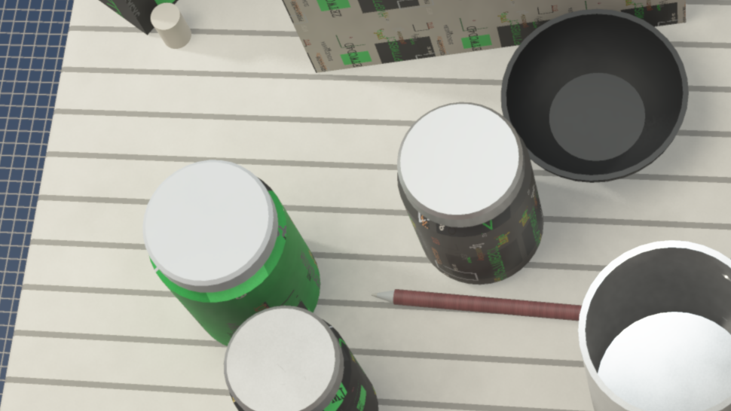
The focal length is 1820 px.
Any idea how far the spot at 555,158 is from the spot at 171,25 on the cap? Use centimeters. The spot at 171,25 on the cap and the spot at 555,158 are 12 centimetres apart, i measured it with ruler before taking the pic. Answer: 12
